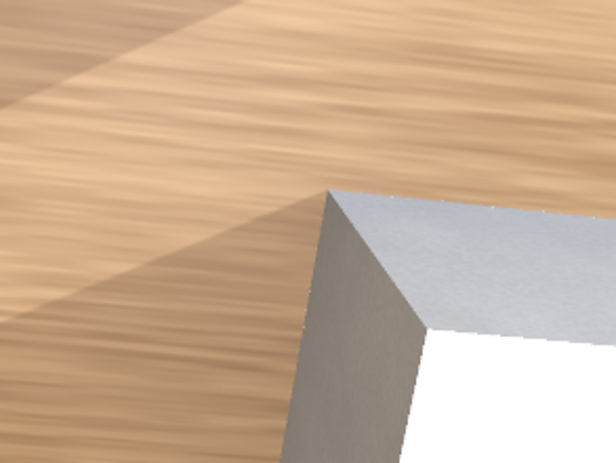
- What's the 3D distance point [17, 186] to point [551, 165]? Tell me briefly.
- Around 7.5 cm, point to point.
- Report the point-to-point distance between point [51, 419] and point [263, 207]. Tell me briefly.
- approx 4.4 cm
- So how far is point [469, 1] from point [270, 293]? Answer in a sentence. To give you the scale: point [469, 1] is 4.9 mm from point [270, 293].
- That 4.9 mm doesn't fit this picture. I'd estimate 4.9 cm.
